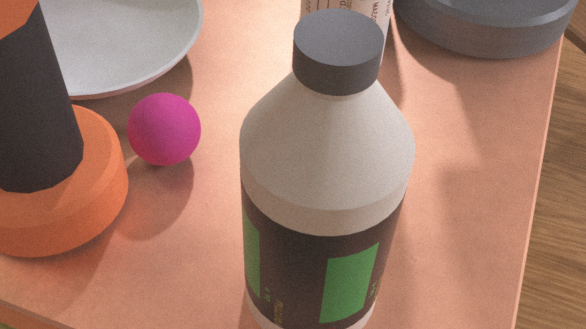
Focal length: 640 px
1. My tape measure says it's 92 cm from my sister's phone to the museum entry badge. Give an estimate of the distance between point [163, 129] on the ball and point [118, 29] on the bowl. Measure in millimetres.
About 143mm.
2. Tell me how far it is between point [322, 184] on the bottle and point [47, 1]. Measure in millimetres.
It's about 331mm.
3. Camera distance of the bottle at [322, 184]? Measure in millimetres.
225mm, roughly.
